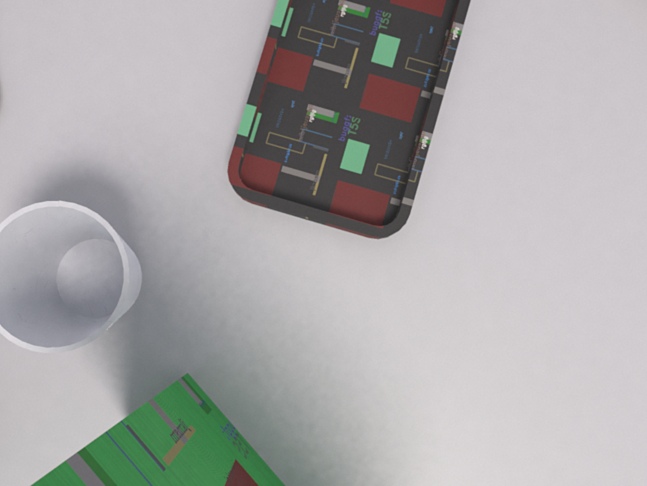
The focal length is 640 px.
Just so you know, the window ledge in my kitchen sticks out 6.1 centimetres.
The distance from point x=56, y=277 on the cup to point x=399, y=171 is 23.7 centimetres.
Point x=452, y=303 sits 42.8 centimetres from the camera.
